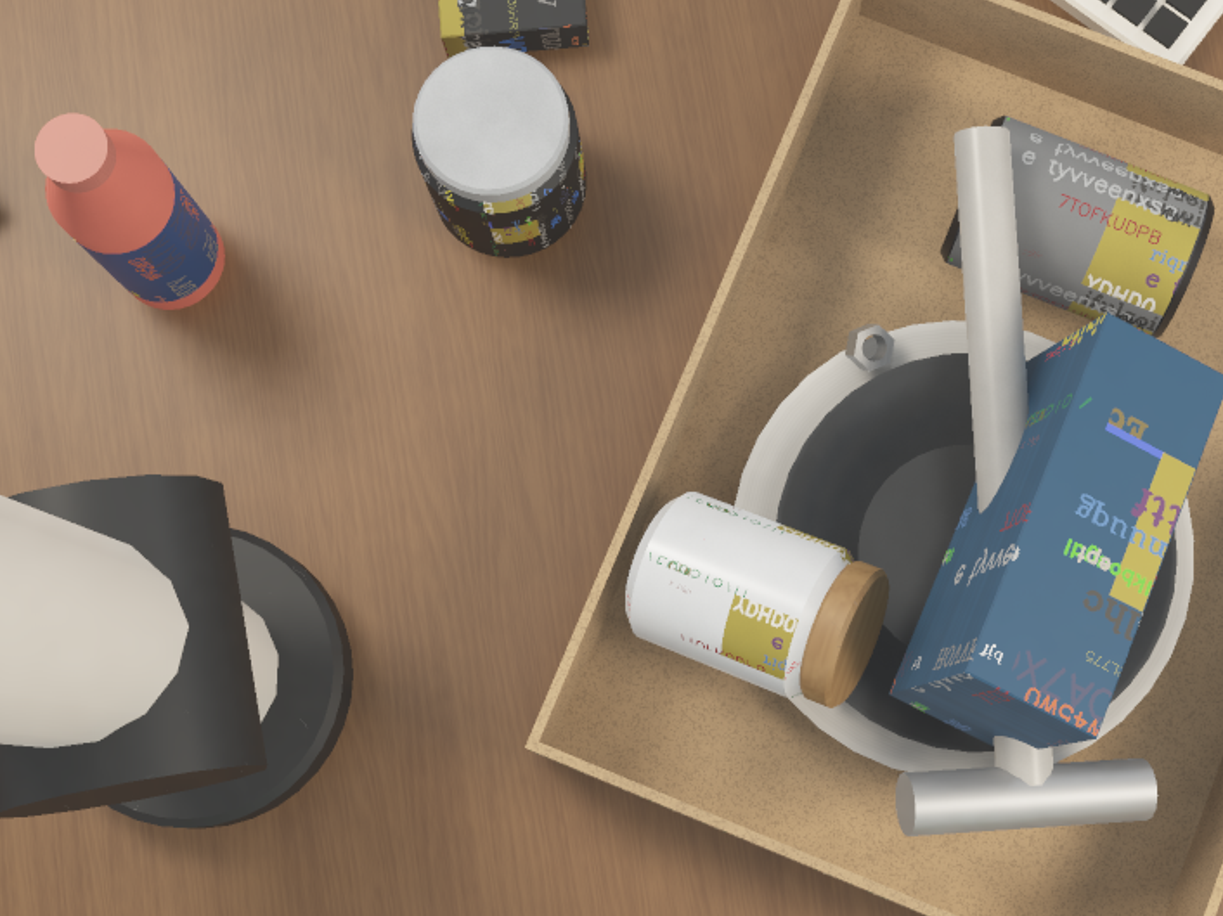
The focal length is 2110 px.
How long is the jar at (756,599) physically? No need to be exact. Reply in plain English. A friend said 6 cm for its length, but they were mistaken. The longest visible dimension of the jar at (756,599) is 11 cm.
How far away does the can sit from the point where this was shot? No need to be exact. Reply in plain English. The distance from the camera to the can is 95 cm.
